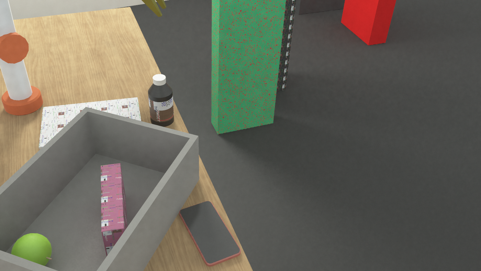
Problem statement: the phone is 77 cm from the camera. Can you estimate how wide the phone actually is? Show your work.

Depth = 77.0 cm (given)
Opposite edges: (193, 241), (225, 224)
Size in the image = √((225 − 193)² + (241 − 224)²) = 36 px
Focal length ≈ 480 px
Physical size = depth × size in the image / focal length = 77.0 × 36 / 480 = 5.8 cm
